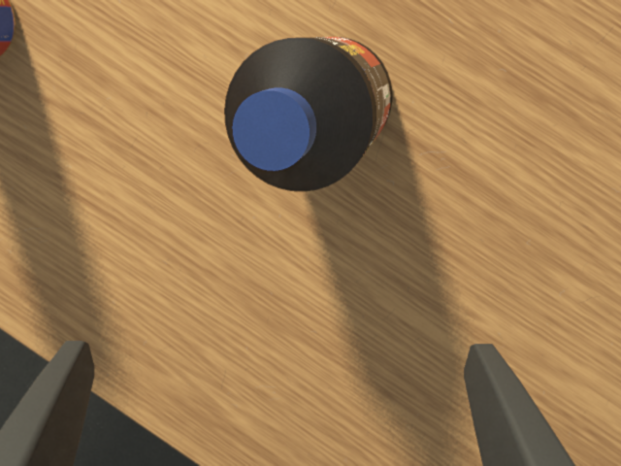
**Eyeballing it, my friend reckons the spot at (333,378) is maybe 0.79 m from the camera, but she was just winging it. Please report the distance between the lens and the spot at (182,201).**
About 0.401 m

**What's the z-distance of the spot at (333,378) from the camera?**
About 0.417 m

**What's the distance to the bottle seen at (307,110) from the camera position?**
About 0.232 m

